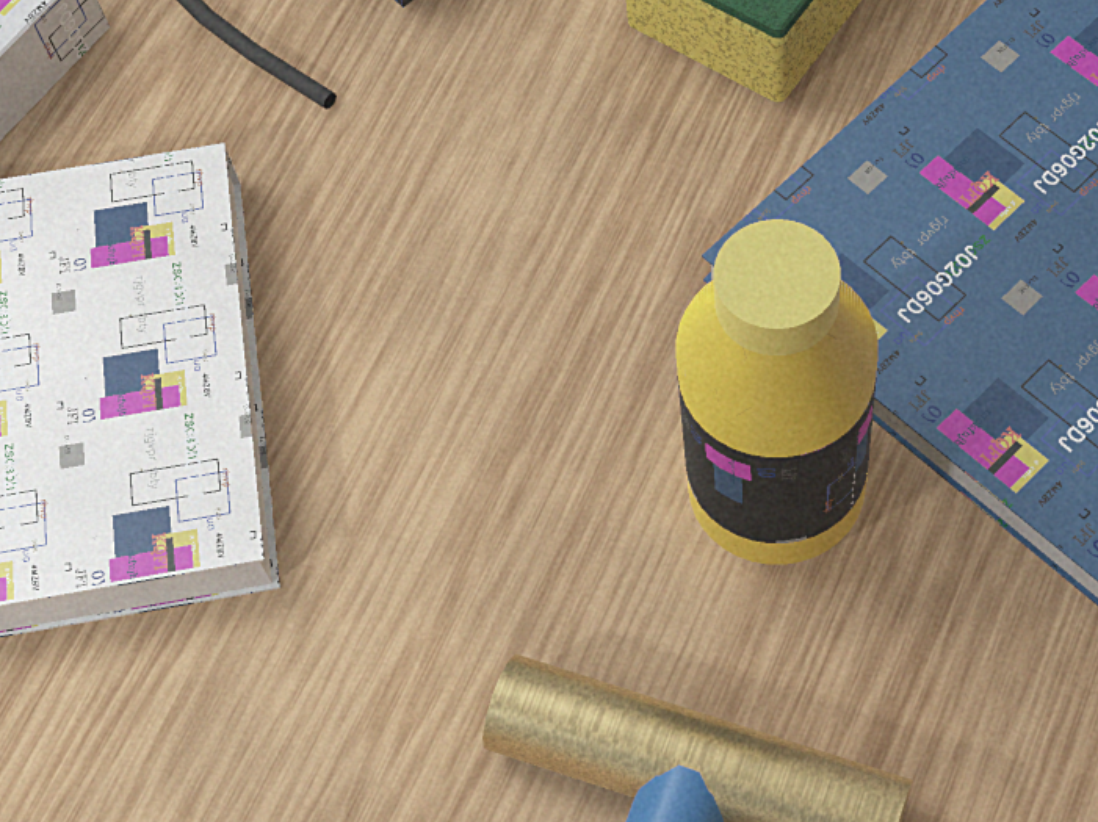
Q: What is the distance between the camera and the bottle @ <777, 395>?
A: roughly 50.5 centimetres
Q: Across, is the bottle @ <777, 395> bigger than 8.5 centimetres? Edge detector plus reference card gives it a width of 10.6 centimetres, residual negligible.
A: yep
